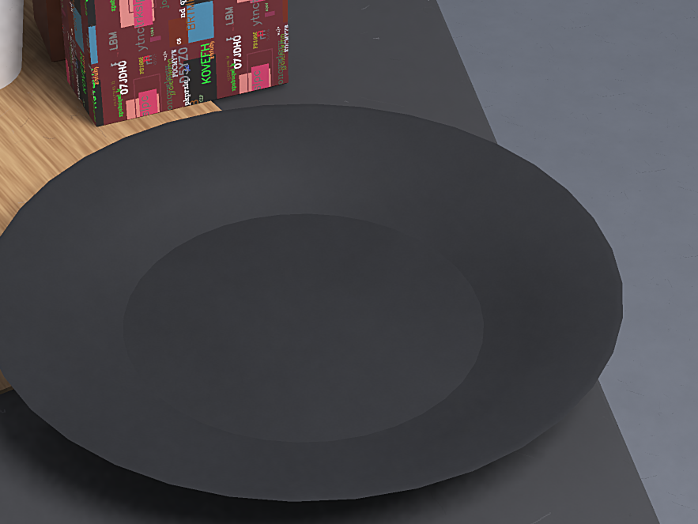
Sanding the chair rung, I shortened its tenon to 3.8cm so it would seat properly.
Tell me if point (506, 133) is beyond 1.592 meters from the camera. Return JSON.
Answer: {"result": true}
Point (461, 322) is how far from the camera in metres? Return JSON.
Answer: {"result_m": 0.763}
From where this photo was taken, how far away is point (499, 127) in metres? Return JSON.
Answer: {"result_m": 2.515}
